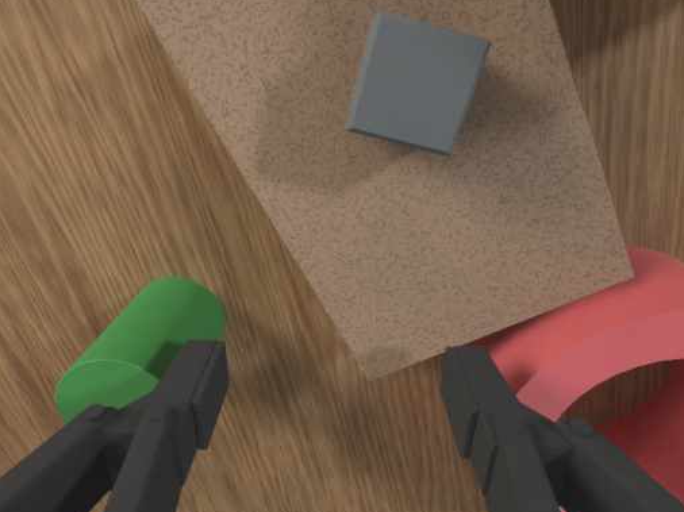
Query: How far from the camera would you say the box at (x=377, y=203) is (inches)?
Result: The camera is 5.2 inches from the box at (x=377, y=203).
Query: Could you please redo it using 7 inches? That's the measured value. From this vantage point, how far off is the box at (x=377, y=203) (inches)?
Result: According to the information above, 7 inches.
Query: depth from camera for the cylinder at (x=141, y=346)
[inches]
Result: 7.2 inches.
